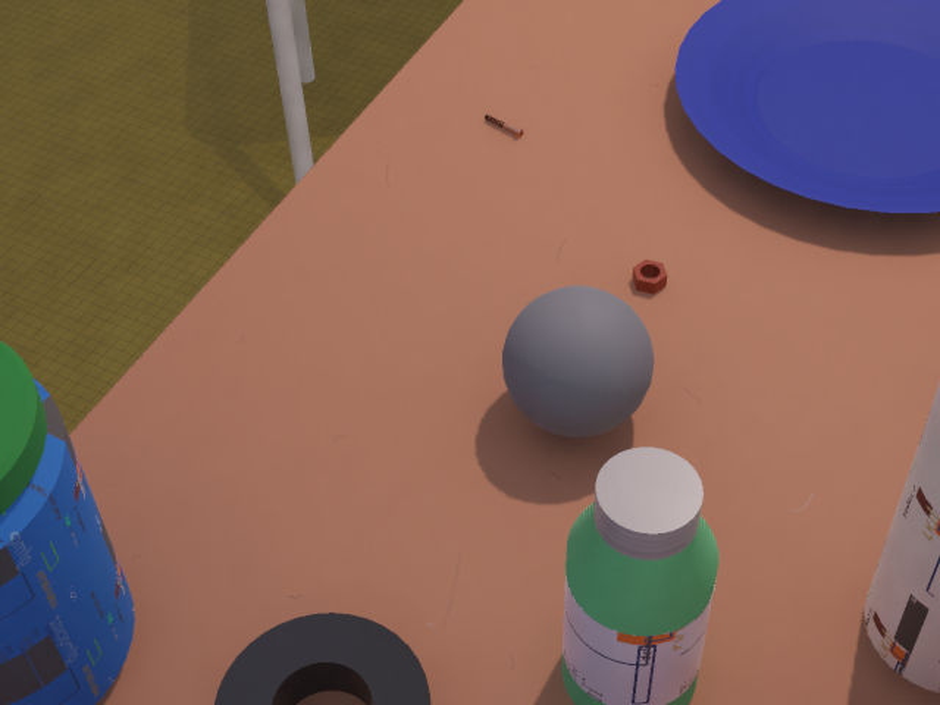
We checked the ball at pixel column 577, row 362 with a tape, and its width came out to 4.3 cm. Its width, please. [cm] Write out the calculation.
Real size: about 4.3 cm (as stated)
Answer: 4.3 cm
